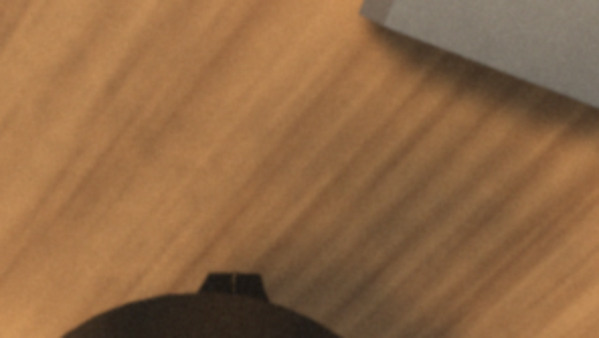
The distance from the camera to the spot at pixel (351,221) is 0.15m.
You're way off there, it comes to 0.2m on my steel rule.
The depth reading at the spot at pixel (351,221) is 0.2m.
